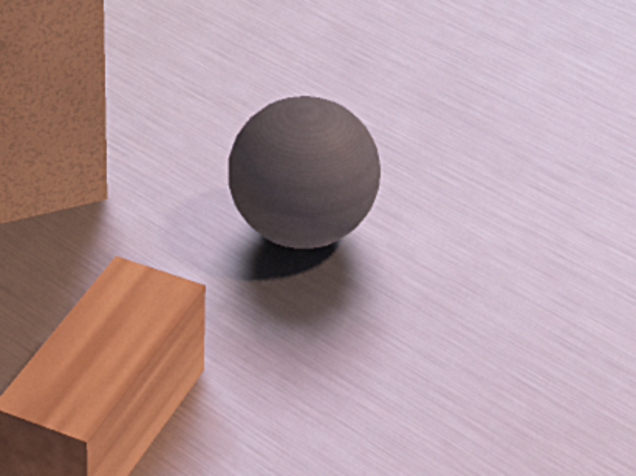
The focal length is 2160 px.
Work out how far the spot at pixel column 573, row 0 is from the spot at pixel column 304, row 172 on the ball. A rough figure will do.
0.12 m.
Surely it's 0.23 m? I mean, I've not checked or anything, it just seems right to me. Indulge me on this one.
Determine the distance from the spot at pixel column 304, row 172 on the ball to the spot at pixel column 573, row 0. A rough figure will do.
0.12 m.
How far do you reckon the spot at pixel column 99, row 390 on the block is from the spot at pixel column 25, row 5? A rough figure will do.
0.08 m.
